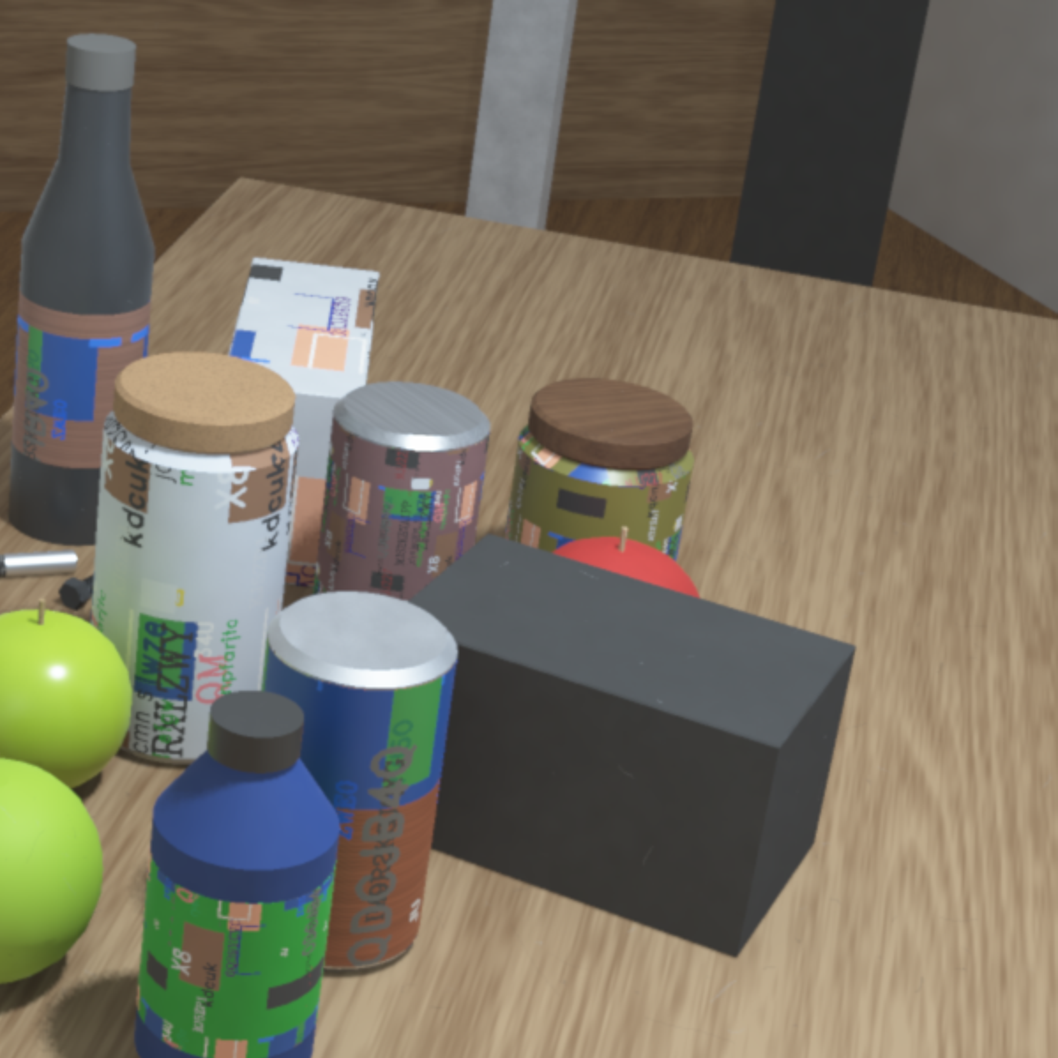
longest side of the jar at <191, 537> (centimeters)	16.2
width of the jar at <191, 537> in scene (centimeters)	7.4
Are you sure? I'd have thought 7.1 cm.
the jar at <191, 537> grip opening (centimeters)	7.4
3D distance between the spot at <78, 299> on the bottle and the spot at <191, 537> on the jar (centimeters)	20.5
